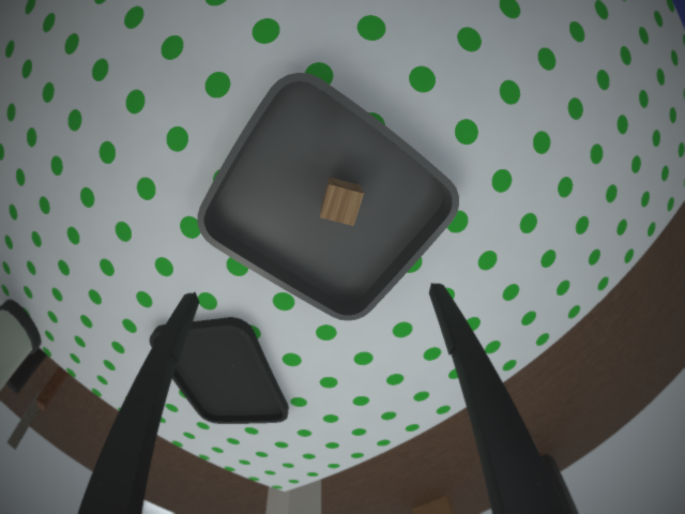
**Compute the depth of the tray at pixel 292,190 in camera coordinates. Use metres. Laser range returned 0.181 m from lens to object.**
0.181 m

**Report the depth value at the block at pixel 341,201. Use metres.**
0.166 m

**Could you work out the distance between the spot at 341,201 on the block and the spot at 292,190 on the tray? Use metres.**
0.035 m

